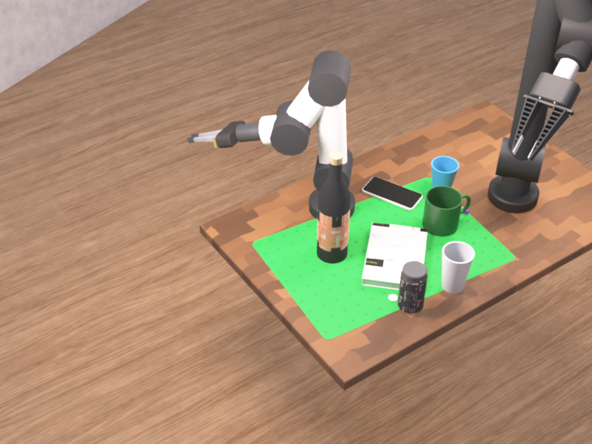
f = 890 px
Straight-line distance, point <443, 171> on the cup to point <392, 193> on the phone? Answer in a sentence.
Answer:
A string stretched from point <443, 171> on the cup to point <392, 193> on the phone would measure 0.5 ft.
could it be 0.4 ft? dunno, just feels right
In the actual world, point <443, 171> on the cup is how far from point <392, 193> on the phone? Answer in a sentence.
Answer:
As the crow flies, point <443, 171> on the cup to point <392, 193> on the phone is 0.5 ft.
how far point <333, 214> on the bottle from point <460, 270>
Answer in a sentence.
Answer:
Between point <333, 214> on the bottle and point <460, 270>, the distance is 1 ft.
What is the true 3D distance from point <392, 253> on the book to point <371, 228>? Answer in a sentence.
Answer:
The Euclidean distance from point <392, 253> on the book to point <371, 228> measures 0.3 ft.
